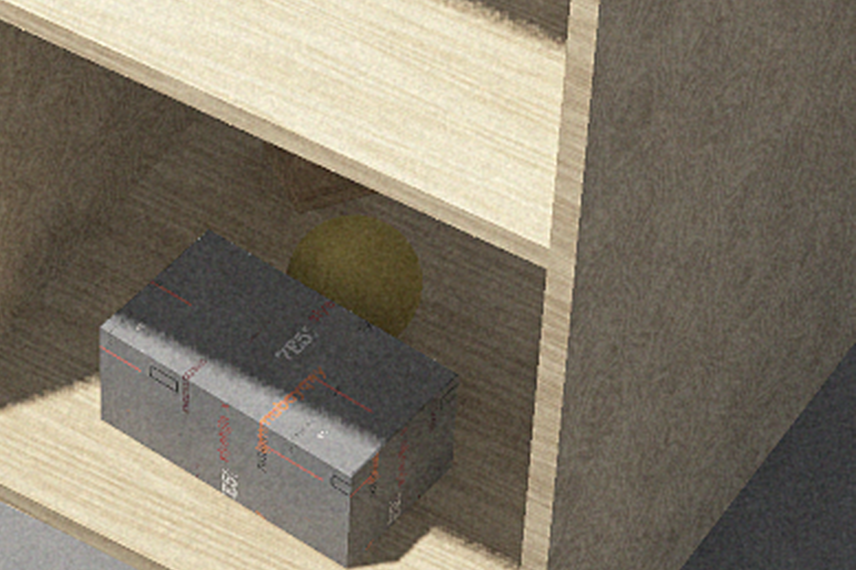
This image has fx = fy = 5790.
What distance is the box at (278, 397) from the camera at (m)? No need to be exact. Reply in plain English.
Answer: The scene depth at the box at (278, 397) is 2.4 m.
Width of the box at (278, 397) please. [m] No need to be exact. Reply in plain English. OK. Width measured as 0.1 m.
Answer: For the box at (278, 397), the width is 0.1 m.
